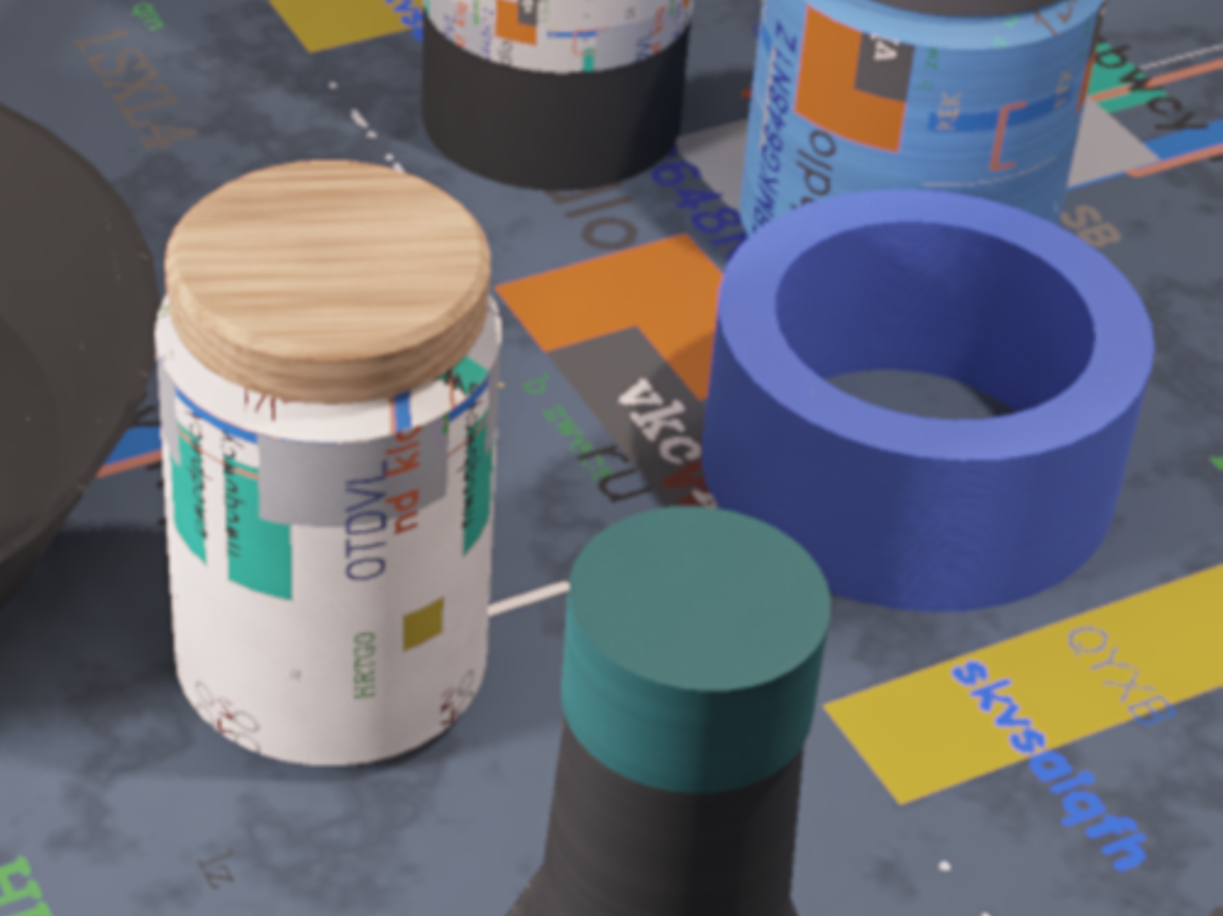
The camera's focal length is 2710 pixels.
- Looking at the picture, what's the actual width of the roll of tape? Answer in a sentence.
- The span of the roll of tape from edge to edge is 9.9cm.
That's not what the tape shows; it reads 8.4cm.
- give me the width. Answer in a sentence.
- The span of the roll of tape from edge to edge is 8.4cm.
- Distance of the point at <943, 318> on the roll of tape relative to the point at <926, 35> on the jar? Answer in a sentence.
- The 3D distance between the point at <926, 35> on the jar and the point at <943, 318> on the roll of tape comes to 6.4cm.
